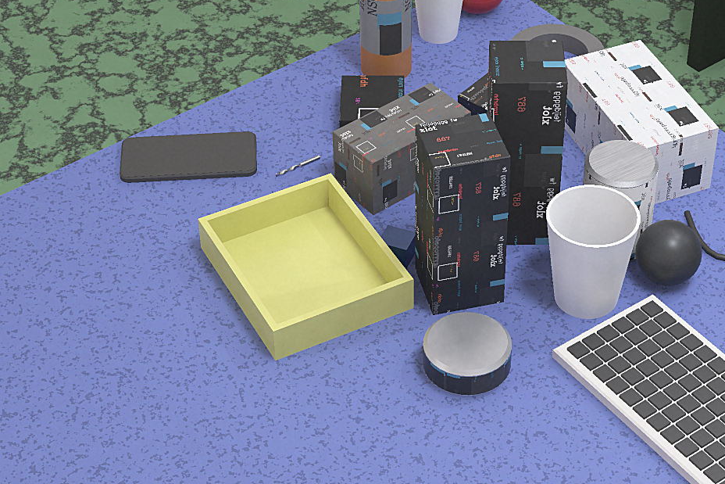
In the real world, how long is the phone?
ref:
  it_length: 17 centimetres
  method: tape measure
17 centimetres
